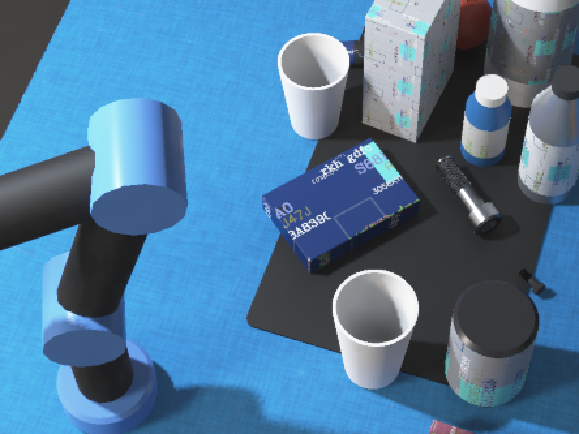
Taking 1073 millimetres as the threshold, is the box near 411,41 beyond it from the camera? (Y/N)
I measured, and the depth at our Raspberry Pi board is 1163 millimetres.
Y

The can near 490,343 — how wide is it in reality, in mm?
72

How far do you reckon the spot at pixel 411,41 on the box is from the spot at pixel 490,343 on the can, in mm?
294

